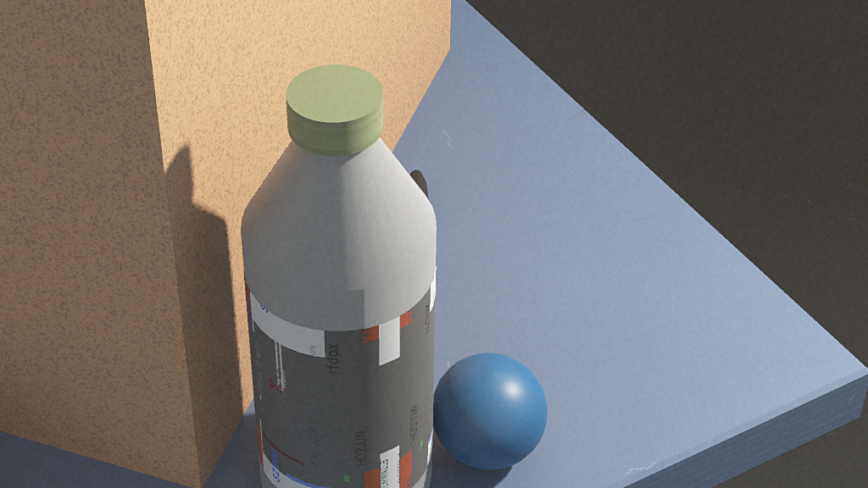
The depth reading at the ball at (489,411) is 587 mm.
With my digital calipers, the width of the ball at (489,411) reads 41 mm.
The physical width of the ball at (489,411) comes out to 41 mm.
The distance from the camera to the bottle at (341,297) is 515 mm.
